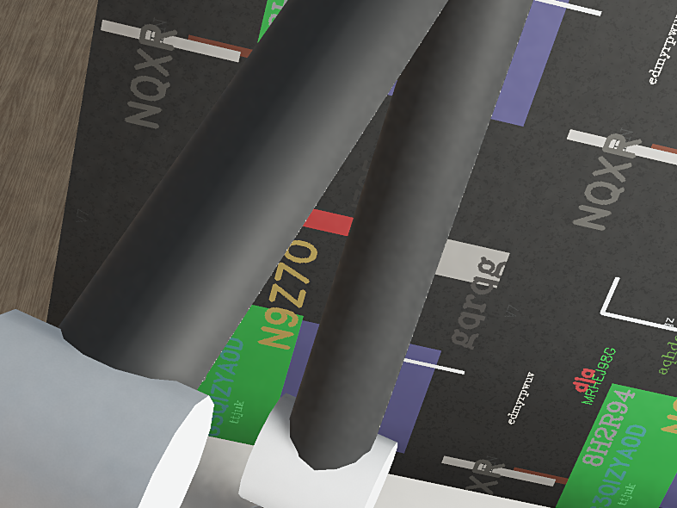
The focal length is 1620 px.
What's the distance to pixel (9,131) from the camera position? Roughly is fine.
Maybe 113 in.
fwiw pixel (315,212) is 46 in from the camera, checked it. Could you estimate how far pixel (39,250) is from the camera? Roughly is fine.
103 in from the camera.
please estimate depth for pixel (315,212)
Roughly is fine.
Depth: 46 in.
